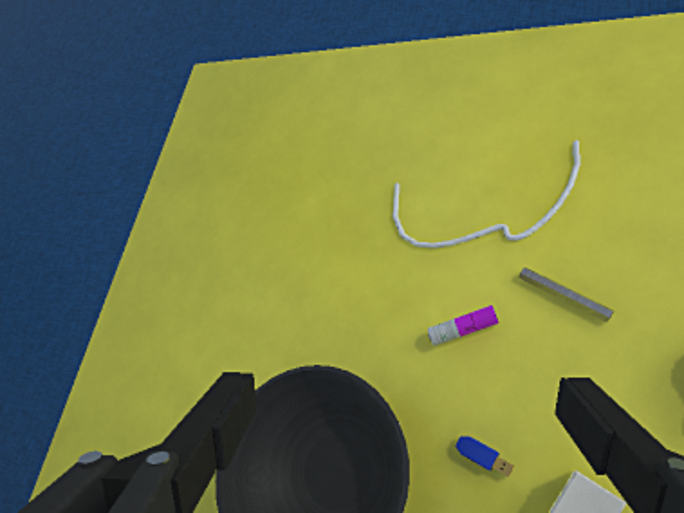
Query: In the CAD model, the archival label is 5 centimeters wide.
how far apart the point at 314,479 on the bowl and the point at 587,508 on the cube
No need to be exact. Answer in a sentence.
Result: A straight line from the point at 314,479 on the bowl to the point at 587,508 on the cube would be 19 centimeters long.
